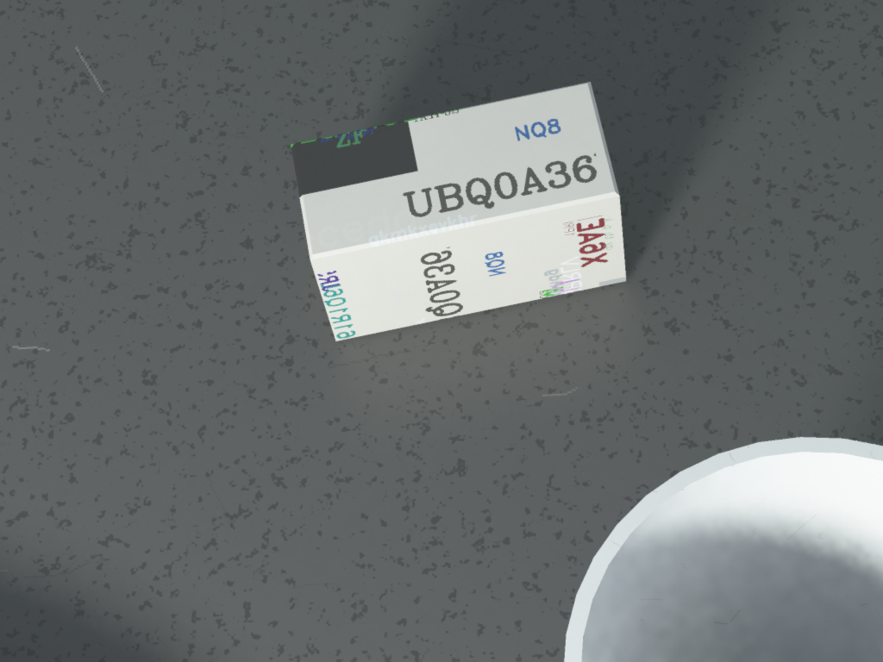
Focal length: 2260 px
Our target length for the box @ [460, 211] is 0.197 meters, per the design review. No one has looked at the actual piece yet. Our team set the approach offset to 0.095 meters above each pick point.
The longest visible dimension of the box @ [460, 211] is 0.07 meters.
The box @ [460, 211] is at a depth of 0.503 meters.
